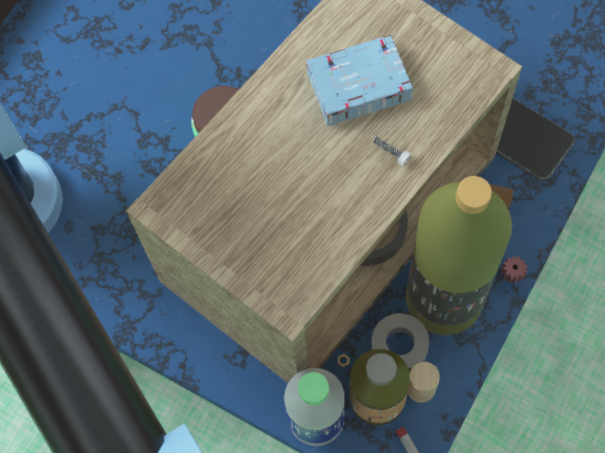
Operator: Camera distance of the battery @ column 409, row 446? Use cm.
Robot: 120.7 centimetres
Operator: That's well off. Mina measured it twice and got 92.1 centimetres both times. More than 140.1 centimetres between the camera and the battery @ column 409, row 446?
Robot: no
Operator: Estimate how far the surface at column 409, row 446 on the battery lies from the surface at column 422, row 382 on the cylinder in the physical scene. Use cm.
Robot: 5.9 centimetres
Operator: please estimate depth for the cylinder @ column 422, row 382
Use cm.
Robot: 90.5 centimetres
